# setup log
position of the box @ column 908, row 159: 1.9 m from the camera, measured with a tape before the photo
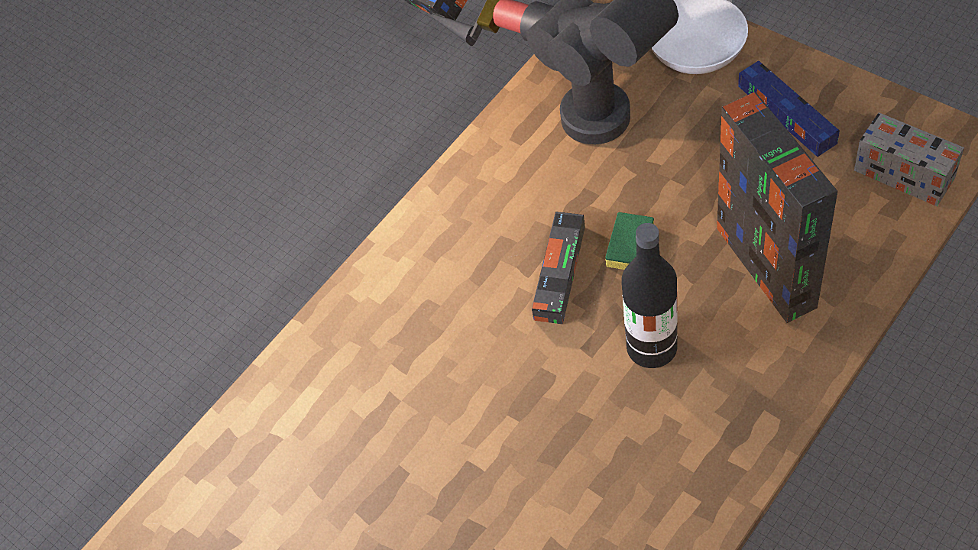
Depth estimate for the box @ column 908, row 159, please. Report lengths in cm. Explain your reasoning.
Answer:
Depth ≈ 190.0 cm, as given
There's nothing to calculate: the depth is 190.0 cm.
